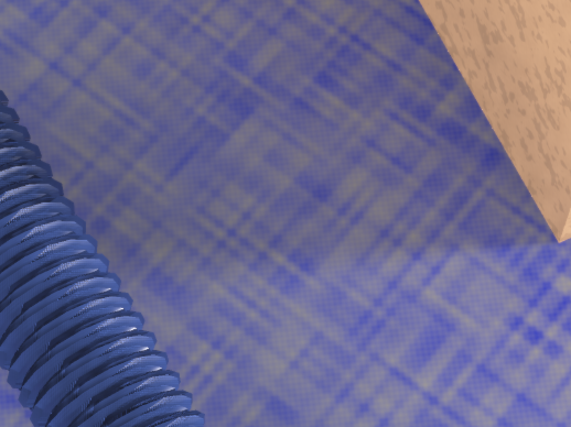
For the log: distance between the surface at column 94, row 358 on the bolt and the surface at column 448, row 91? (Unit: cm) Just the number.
7.8
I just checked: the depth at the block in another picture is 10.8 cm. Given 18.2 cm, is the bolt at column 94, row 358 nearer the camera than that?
No
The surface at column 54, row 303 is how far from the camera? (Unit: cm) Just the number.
28.8
